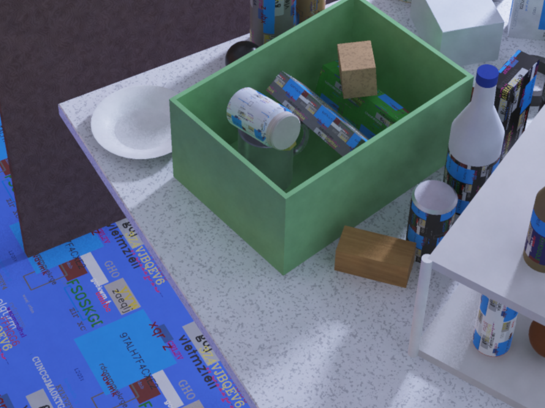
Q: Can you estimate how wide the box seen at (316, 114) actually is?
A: Around 0.04 metres, I'd say.
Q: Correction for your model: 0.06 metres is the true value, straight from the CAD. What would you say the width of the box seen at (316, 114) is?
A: 0.06 metres
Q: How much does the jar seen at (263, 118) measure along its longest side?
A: 0.16 metres end to end.
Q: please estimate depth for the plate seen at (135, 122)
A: The depth is 3.02 metres.
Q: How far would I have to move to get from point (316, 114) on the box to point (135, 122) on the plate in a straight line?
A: 0.45 metres
